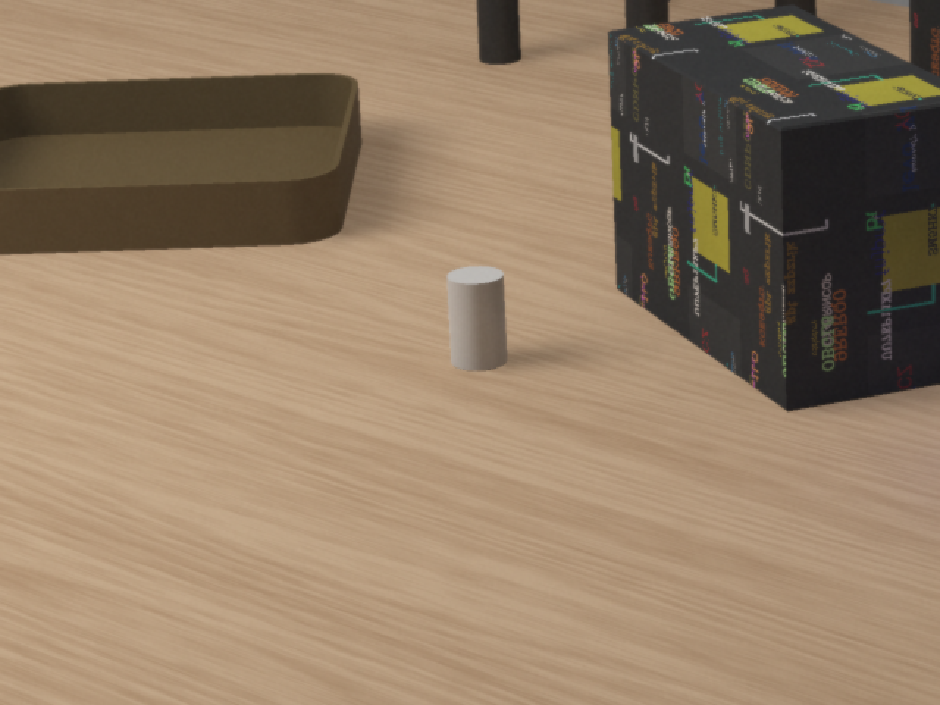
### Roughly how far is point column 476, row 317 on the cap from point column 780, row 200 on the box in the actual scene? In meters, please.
0.11m

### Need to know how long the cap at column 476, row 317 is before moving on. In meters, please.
0.031m

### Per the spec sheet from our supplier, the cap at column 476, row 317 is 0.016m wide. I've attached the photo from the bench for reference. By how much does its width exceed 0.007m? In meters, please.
0.009m

